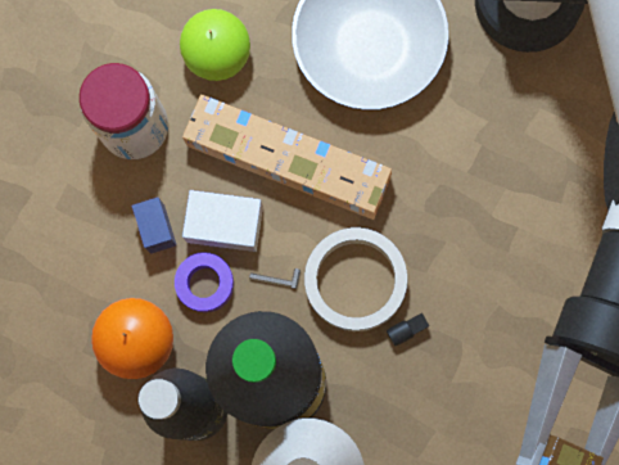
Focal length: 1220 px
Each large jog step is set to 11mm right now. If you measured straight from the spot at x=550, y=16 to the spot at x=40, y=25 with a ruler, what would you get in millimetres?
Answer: About 510mm
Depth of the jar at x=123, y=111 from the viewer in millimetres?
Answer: About 1117mm
